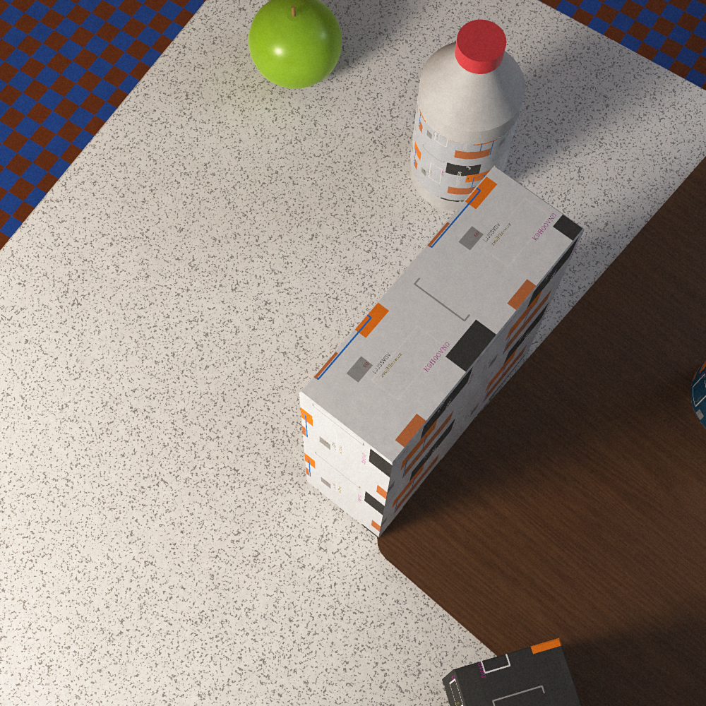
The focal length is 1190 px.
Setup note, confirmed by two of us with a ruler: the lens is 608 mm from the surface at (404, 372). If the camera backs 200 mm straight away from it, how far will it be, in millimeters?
808 mm
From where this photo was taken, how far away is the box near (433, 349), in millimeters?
612 mm
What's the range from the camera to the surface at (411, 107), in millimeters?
886 mm
